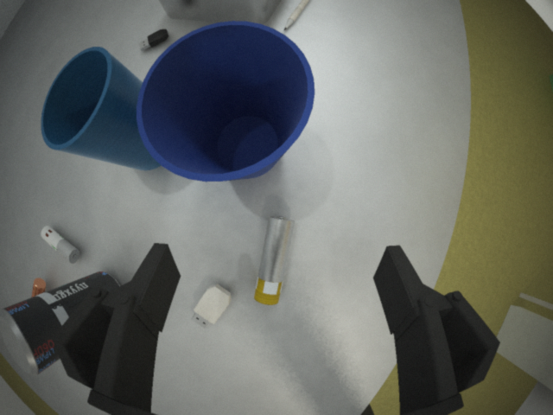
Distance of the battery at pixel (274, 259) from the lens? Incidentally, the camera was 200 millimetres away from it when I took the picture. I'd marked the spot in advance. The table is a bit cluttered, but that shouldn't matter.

200 millimetres

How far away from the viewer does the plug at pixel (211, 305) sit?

212 millimetres

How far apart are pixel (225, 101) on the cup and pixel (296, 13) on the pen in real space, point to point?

161 millimetres

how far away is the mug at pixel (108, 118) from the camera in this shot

114 millimetres

